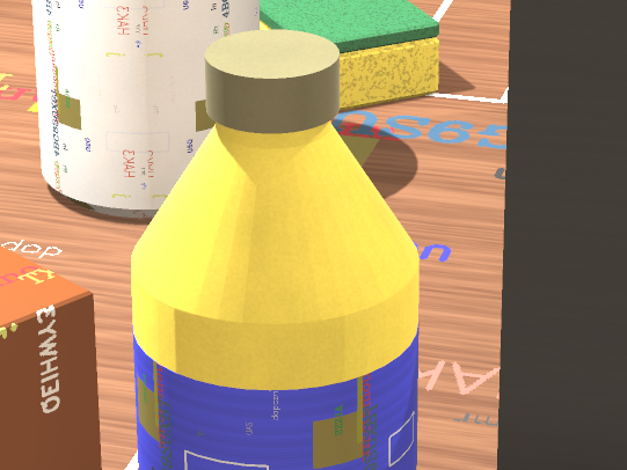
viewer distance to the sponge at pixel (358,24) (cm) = 97
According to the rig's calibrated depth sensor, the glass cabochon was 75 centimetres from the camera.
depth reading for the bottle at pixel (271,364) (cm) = 56
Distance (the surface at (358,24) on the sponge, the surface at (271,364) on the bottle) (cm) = 42
